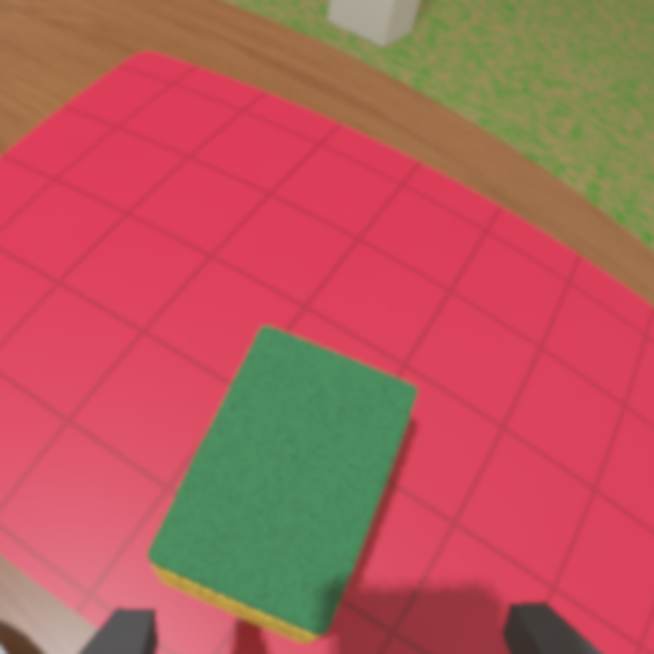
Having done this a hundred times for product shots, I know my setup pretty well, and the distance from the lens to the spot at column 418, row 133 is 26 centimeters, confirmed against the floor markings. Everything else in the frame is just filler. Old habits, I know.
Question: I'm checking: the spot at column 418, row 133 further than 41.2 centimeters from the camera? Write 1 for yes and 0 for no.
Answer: 0

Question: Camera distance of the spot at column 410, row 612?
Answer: 15.2 centimeters

